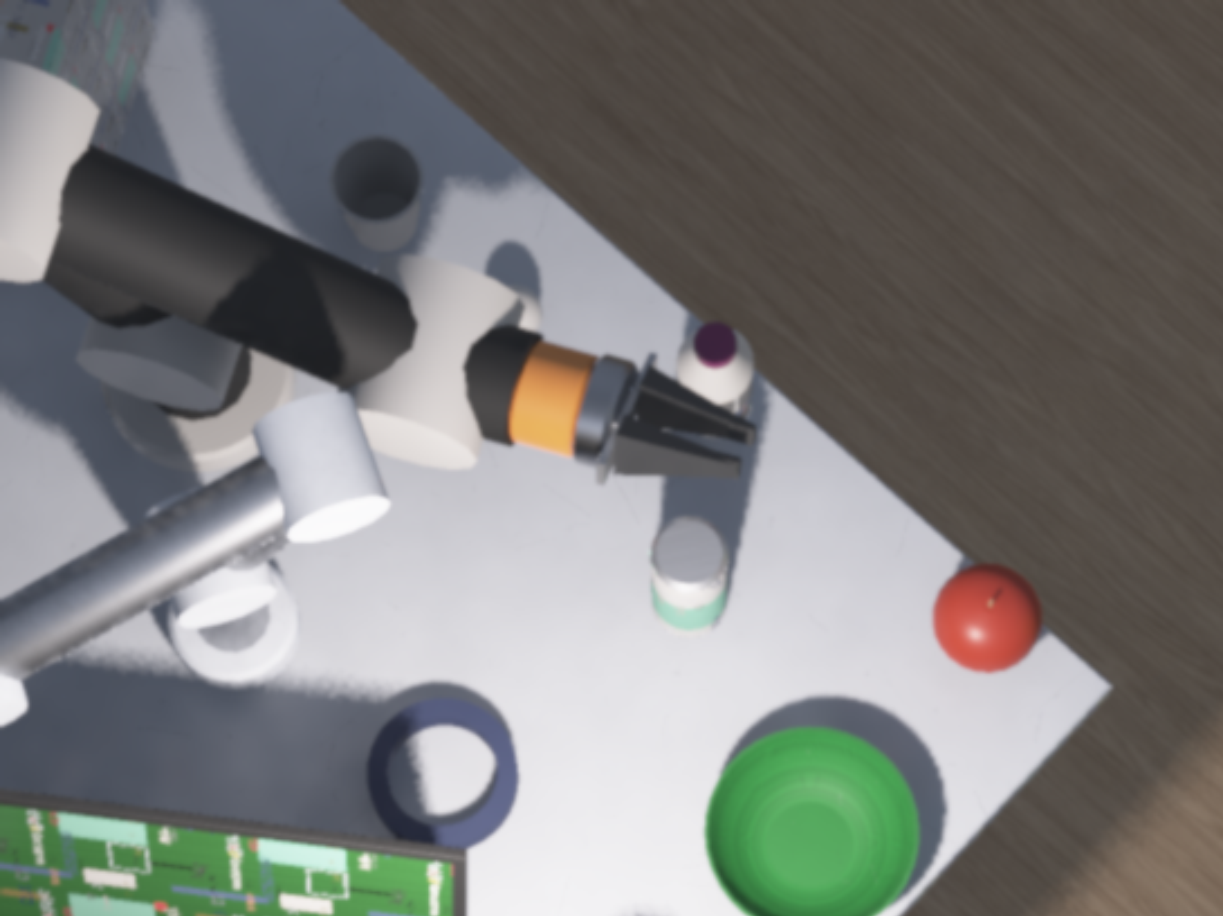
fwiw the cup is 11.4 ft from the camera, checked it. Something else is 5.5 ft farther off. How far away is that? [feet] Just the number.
16.9
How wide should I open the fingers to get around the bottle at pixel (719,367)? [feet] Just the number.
0.2
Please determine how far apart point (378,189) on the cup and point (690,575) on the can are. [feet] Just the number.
1.3
